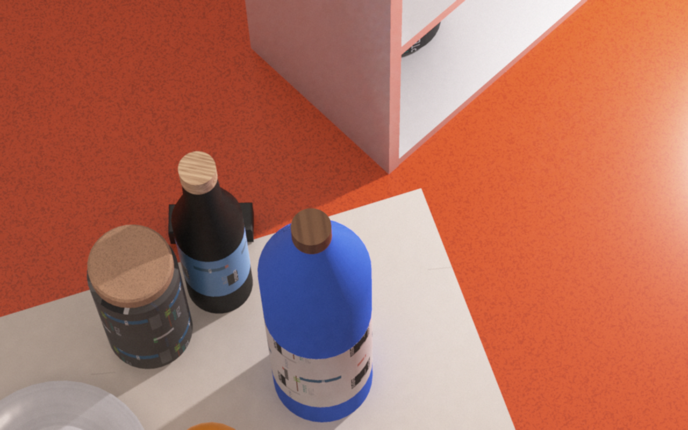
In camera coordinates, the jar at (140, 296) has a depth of 4.8 ft.
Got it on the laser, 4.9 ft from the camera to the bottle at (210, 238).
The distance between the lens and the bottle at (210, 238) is 4.9 ft.
